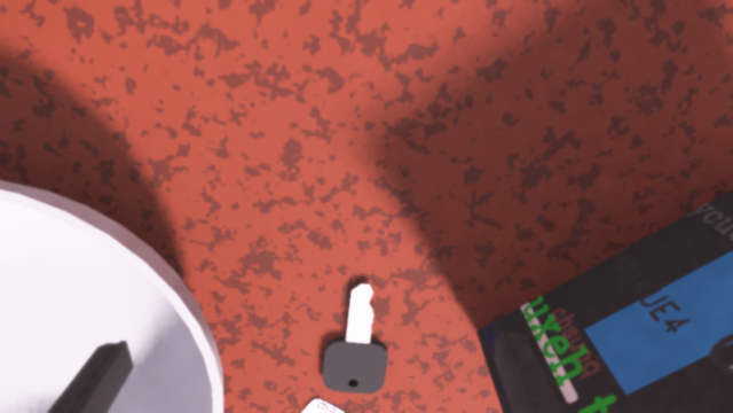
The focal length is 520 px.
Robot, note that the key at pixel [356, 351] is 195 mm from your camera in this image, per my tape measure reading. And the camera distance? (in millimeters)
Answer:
195 mm
